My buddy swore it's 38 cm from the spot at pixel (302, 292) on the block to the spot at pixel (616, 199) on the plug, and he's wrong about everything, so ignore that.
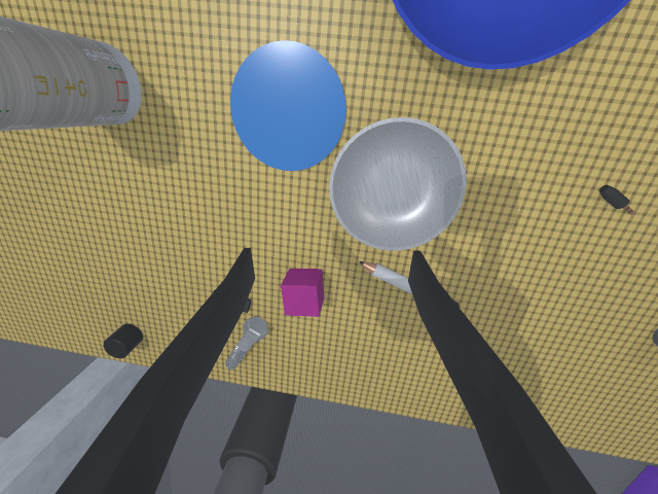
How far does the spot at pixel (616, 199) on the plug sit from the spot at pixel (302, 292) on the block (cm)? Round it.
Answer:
28
